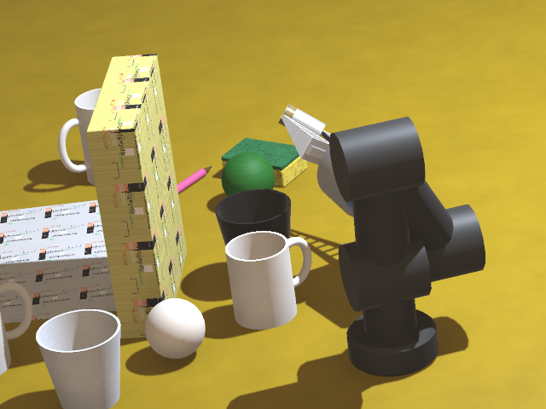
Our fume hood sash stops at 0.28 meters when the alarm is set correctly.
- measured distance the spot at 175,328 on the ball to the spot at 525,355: 0.38 meters
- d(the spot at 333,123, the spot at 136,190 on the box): 0.59 meters
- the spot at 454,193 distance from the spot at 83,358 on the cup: 0.61 meters
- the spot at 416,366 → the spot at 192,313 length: 0.26 meters
